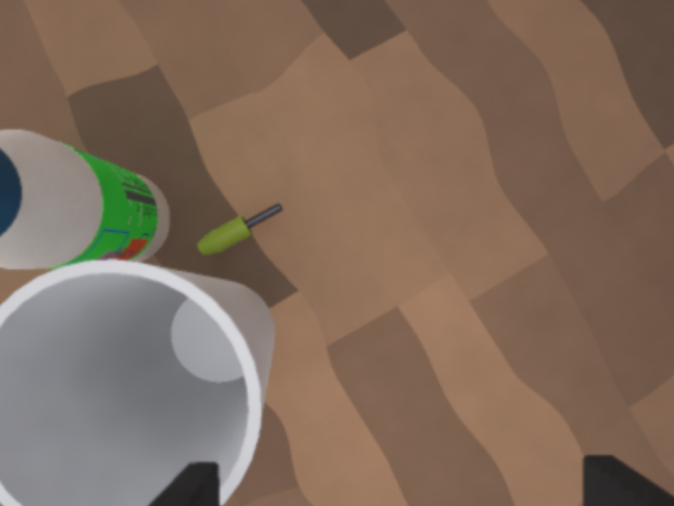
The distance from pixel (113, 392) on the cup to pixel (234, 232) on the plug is 0.082 metres.
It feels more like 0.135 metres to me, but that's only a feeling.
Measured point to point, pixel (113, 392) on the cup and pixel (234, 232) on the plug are 0.082 metres apart.
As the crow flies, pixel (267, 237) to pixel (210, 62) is 0.085 metres.
